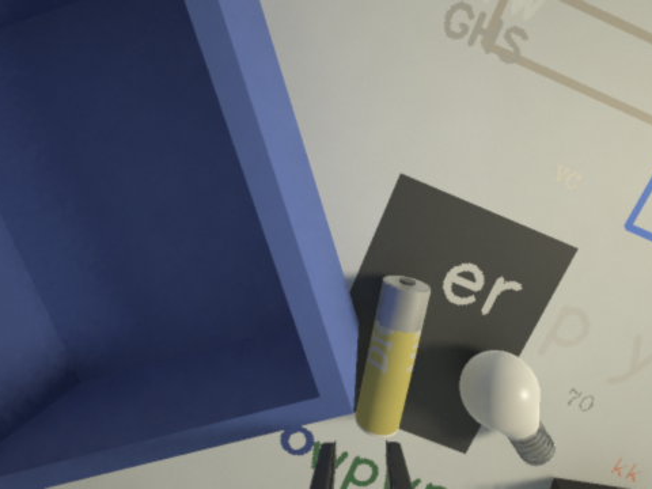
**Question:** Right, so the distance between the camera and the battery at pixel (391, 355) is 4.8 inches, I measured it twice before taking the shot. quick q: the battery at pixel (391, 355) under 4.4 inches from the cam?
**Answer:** no

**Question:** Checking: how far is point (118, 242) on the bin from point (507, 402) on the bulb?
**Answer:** 5.6 inches

